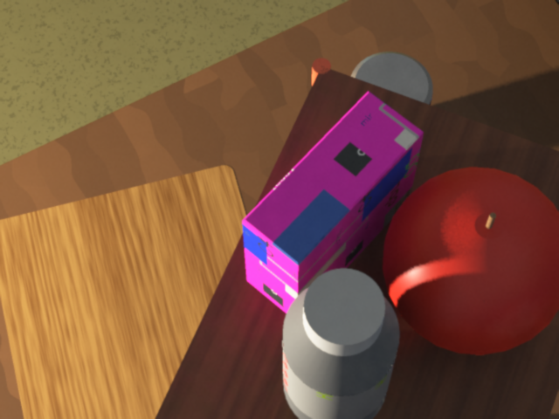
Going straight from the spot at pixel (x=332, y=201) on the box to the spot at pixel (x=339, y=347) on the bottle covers 7.4cm.
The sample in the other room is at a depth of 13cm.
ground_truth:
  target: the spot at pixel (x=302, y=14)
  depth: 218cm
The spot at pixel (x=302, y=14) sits 218cm from the camera.
